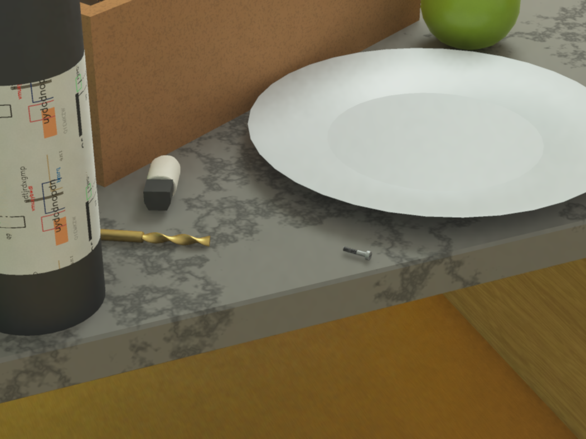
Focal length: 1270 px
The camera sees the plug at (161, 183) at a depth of 815 millimeters.
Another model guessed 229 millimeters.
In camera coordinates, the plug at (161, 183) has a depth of 815 millimeters.
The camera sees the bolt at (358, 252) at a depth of 766 millimeters.
